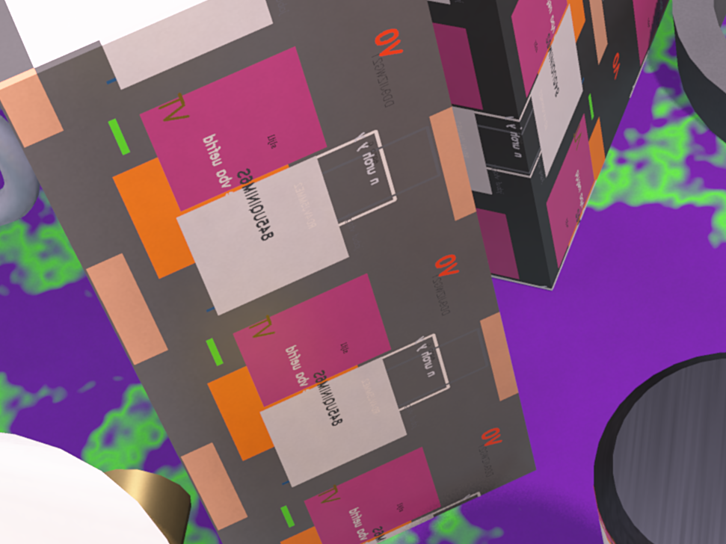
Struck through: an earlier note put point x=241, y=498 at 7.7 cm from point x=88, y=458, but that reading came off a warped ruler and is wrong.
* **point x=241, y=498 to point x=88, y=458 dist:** 8.6 cm
